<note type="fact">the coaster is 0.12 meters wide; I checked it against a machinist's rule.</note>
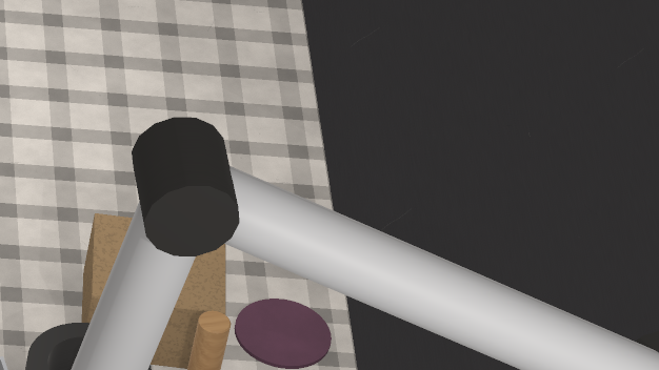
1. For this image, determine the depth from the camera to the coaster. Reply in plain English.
It's 4.78 meters away.
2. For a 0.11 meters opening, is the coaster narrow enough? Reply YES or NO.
NO
